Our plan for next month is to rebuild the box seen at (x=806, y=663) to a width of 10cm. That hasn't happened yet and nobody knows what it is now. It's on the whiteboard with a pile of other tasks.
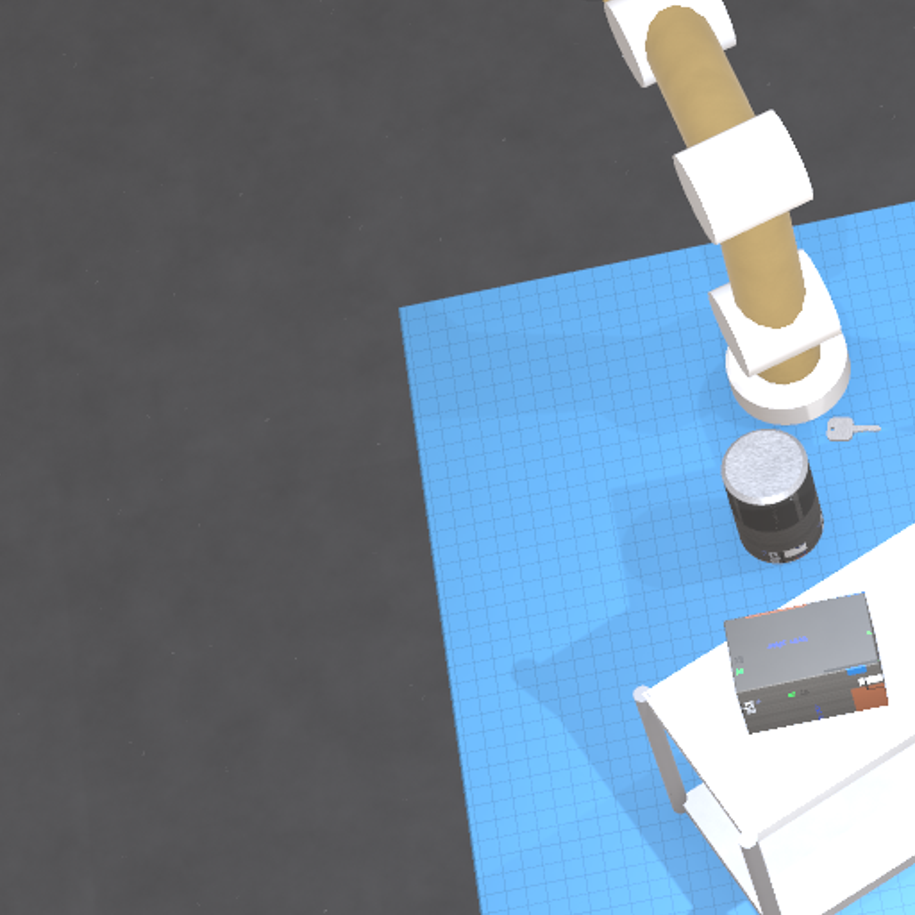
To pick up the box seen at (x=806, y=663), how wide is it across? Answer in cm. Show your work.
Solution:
Depth: about 391.2 cm
Endpoints: (733, 678), (876, 648)
Span in the image = sqrt((876 - 733)^2 + (678 - 648)^2) = 146 px
Focal length: about 5000 px
Actual span = depth * span in the image / focal length = 391.2 * 146 / 5000 = 11.4 cm
